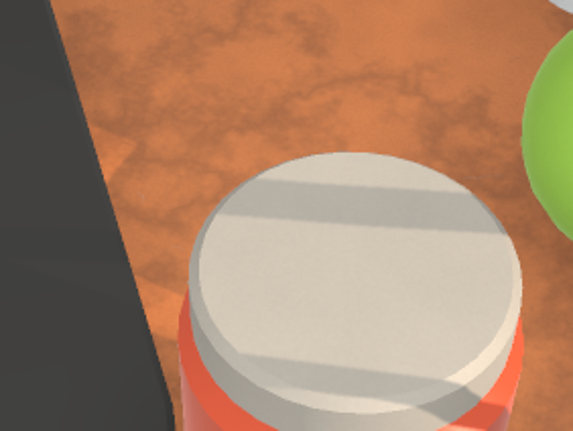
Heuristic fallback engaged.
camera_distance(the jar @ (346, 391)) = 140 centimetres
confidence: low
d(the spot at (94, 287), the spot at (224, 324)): 12.3 centimetres
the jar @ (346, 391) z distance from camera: 25.9 centimetres
